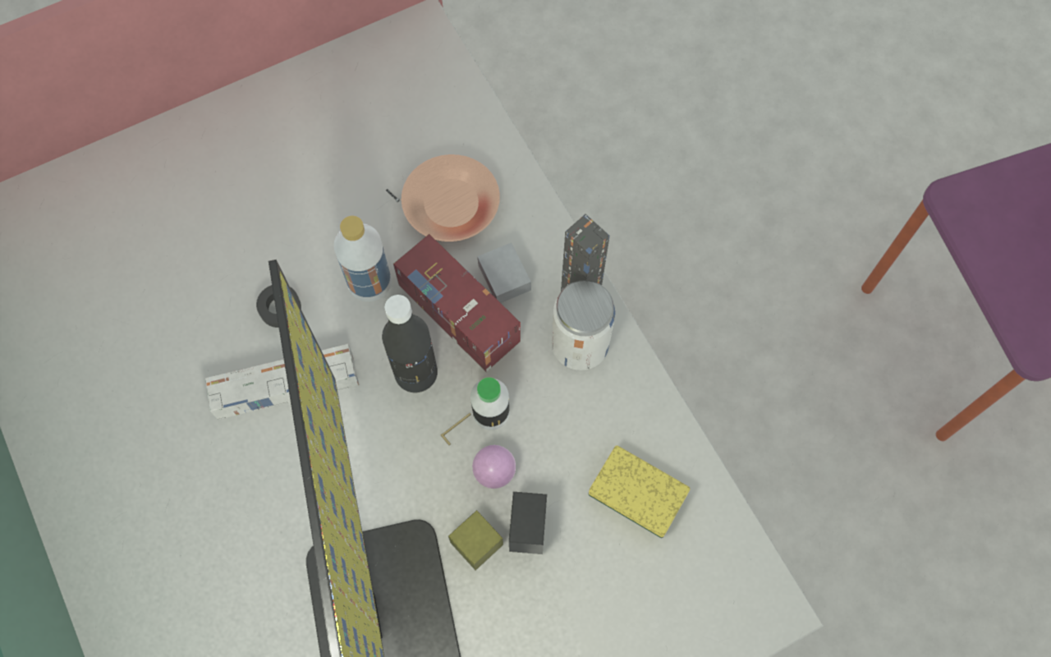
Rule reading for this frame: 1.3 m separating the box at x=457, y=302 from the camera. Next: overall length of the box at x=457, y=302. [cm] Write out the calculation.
Distance from the camera = 130.0 cm (given)
Edge pixels: (407, 251), (508, 352)
Apparent size = sqrt((508 - 407)**2 + (352 - 251)**2) = 143 px
Focal length ~ 1090 px
True size = distance from the camera * apparent size / focal length = 130.0 * 143 / 1090 = 17.1 cm
